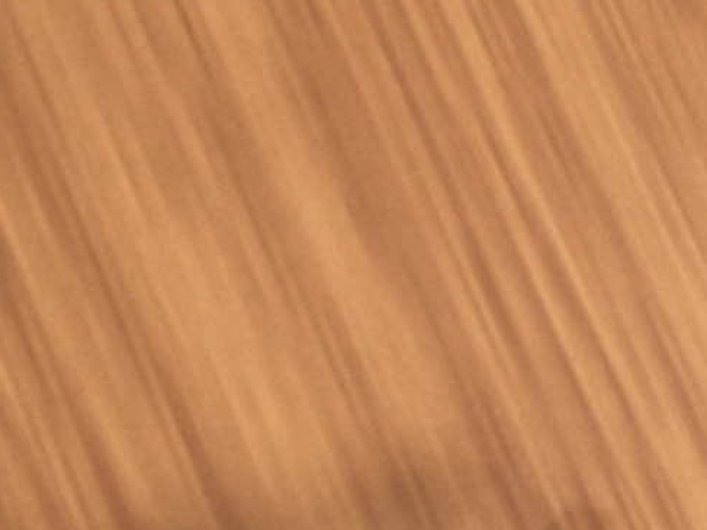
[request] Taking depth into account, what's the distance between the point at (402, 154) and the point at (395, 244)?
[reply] 0.016 metres.
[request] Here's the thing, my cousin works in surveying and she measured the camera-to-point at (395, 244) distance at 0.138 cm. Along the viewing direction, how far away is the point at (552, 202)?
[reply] 0.141 metres.
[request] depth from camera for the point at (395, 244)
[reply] That 0.138 cm doesn't fit this picture. I'd estimate 0.138 metres.
